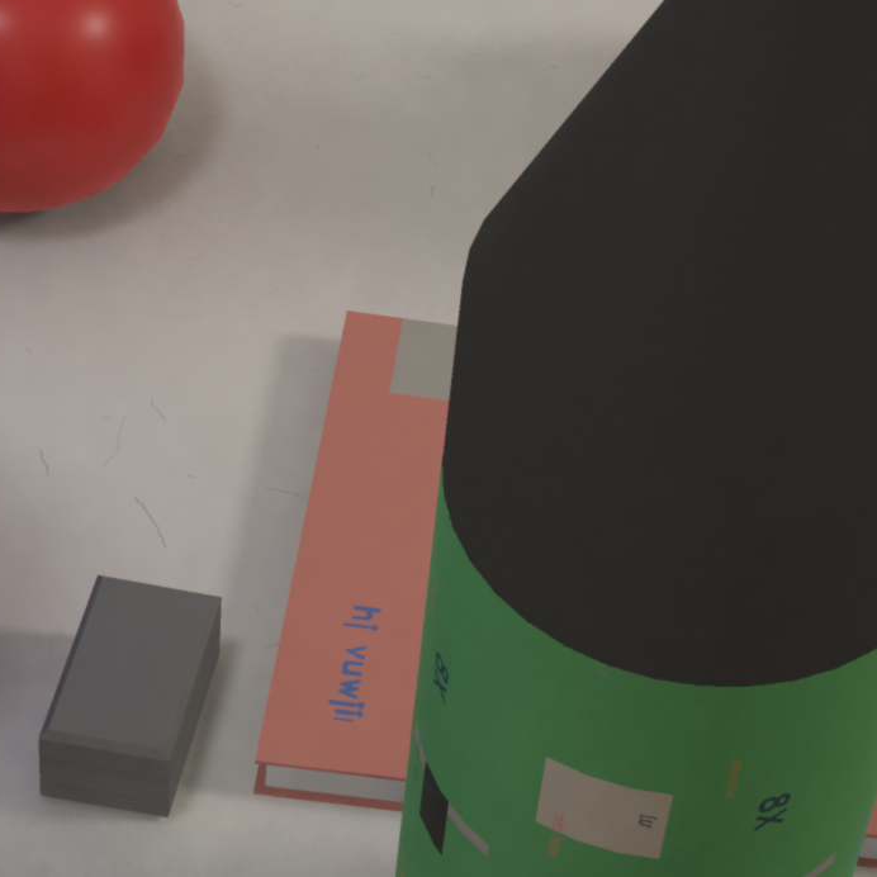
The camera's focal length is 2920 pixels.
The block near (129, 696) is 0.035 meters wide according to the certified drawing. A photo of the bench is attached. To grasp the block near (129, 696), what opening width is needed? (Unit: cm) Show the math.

True size = 3.5 cm (from the question)
So the width is 3.5 cm.
